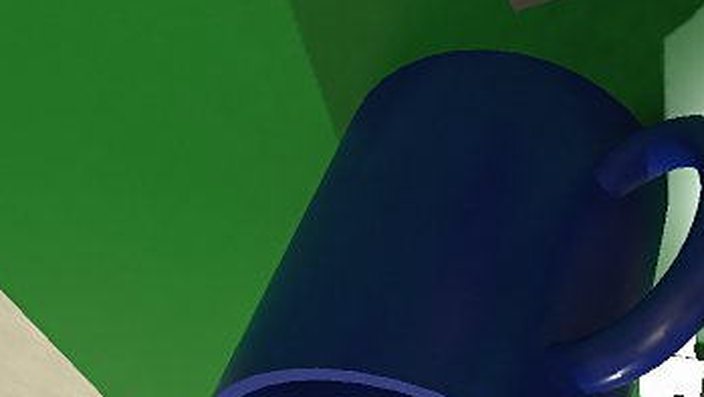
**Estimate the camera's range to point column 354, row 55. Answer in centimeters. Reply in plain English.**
Roughly 25.5 centimeters.

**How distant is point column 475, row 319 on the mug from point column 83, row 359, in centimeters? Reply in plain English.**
I'd say 23.4 centimeters.

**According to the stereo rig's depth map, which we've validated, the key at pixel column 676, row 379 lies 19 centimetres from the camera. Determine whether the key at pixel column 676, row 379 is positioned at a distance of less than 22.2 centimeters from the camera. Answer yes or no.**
Yes

